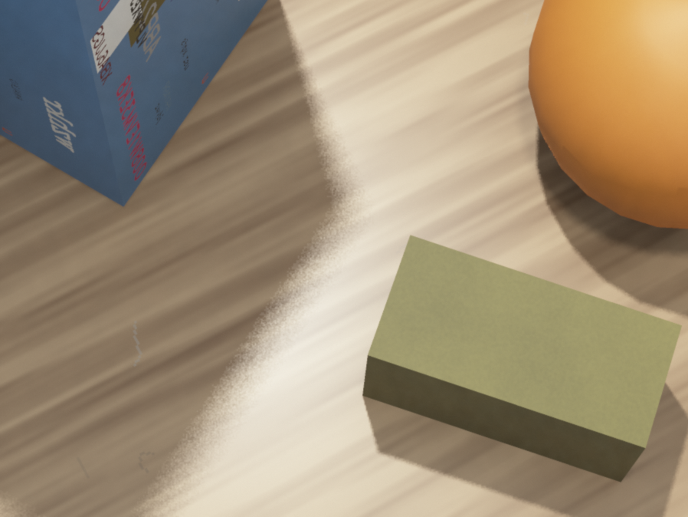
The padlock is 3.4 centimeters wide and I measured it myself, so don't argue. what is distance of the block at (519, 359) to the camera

That's 43.3 centimeters.

